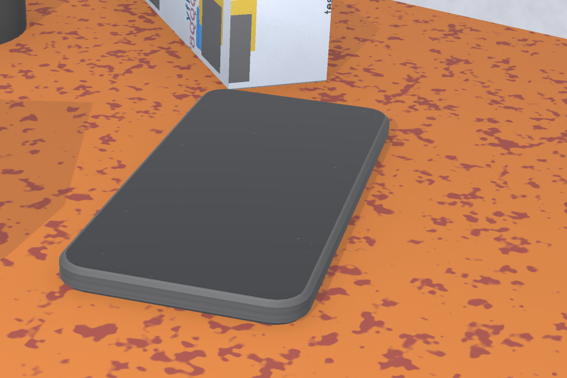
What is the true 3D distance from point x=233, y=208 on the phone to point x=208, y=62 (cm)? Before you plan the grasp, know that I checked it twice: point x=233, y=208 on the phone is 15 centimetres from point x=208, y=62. 15cm
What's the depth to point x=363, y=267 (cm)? Approximately 35.8cm
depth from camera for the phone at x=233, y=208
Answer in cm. Approximately 37.2cm
